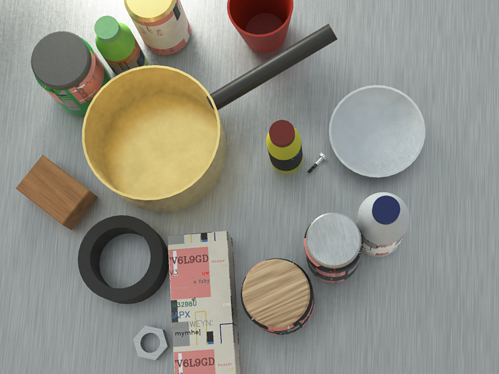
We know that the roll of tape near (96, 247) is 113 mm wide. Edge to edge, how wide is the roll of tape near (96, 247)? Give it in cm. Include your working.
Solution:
True size = 11.3 cm (your figure)
No estimate is needed, so the answer is 11.3 cm.
